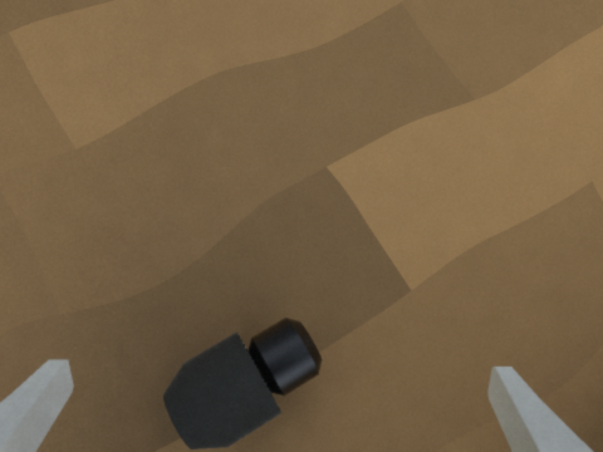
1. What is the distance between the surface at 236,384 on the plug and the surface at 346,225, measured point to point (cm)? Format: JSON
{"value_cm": 5.4}
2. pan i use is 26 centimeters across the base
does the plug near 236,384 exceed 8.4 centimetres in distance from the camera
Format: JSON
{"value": true}
